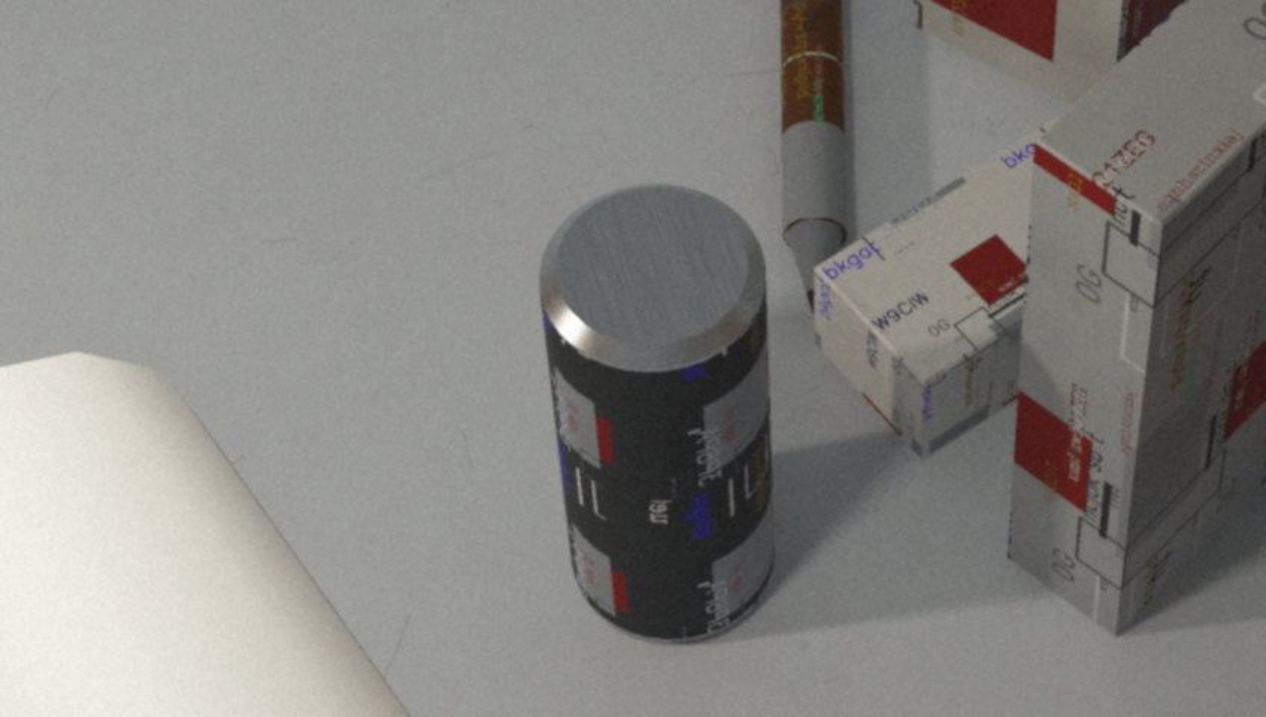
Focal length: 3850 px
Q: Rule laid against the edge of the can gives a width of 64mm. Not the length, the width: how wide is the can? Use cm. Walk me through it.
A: Physical size ≈ 6.4 cm, as given
No estimate is needed, so the answer is 6.4 cm.
